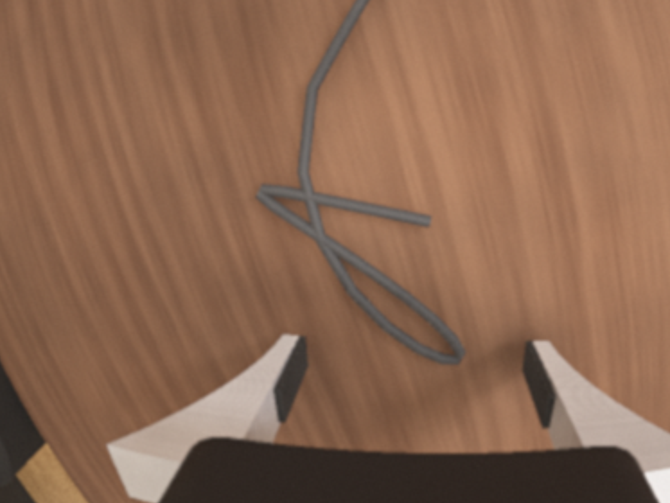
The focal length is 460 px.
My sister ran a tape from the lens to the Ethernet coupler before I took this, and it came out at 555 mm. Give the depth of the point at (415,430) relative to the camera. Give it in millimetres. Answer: 164
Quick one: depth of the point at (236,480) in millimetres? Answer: 64
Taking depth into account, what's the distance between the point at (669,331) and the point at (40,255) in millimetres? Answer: 252
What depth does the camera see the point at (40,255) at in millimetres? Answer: 172
